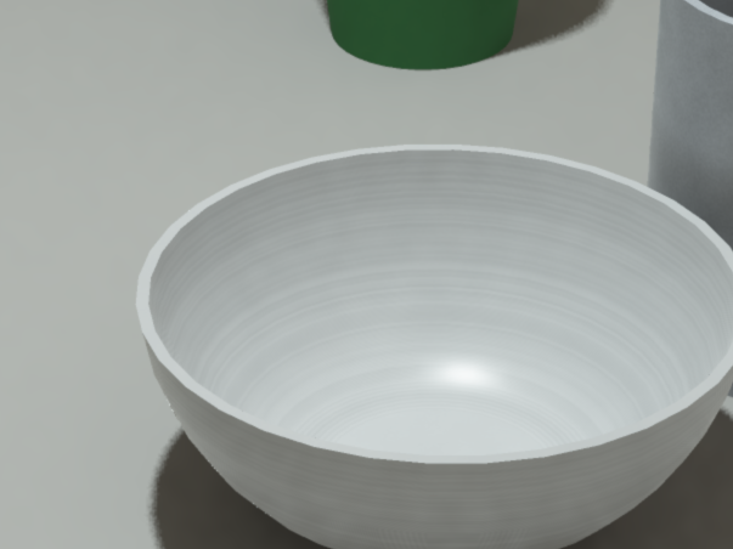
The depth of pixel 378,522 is 593 mm.
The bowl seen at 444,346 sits 702 mm from the camera.
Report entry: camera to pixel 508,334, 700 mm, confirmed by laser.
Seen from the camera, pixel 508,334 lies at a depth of 700 mm.
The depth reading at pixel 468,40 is 865 mm.
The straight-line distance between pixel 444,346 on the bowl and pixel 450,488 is 124 mm.
